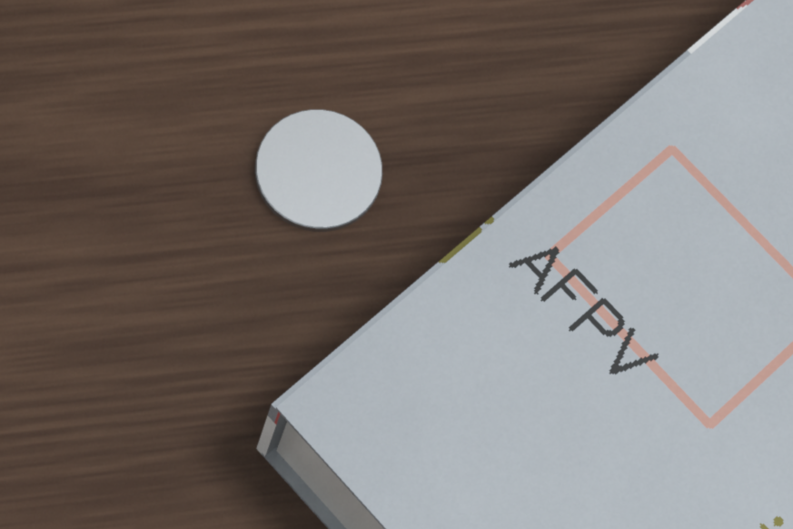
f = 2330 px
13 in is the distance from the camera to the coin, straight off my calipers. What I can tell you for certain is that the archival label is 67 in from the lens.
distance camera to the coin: 13 in
